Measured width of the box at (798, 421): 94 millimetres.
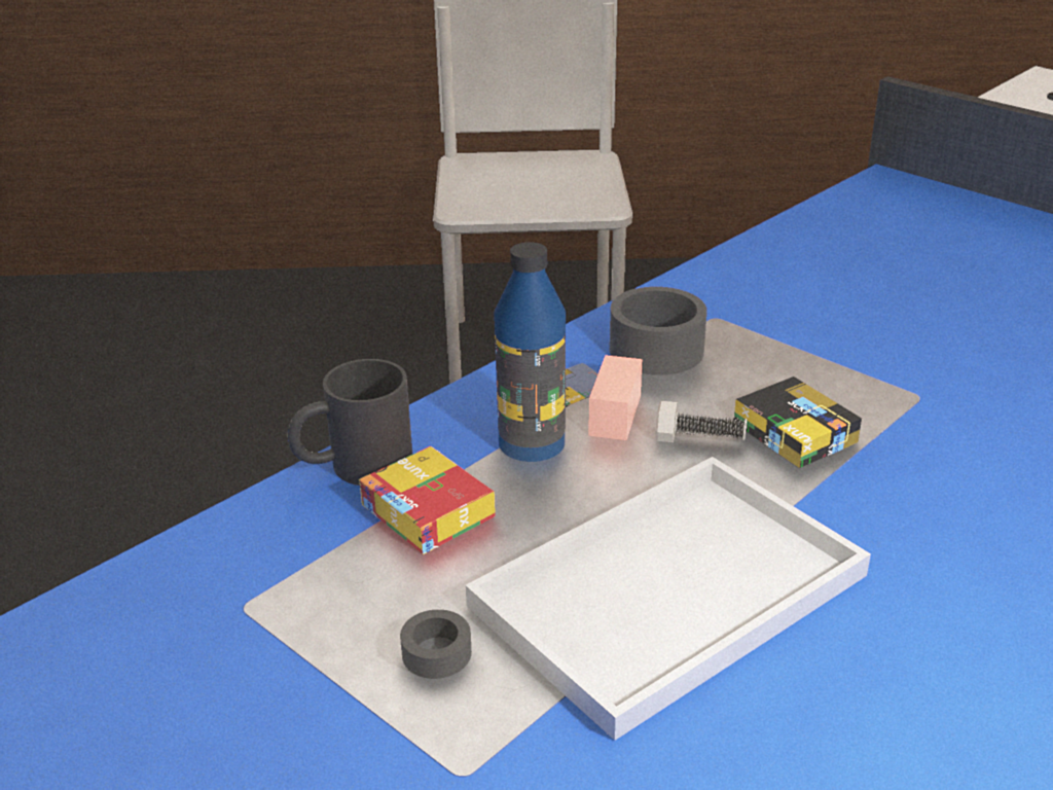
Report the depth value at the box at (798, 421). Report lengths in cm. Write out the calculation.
Actual size = 9.4 cm (as stated)
Endpoints: (750, 393), (840, 449)
Apparent size = √((840 - 750)² + (449 - 393)²) = 106 px
Focal length ≈ 1200 px
Distance = focal length × actual size / apparent size = 1200 × 9.4 / 106 = 106.4 cm
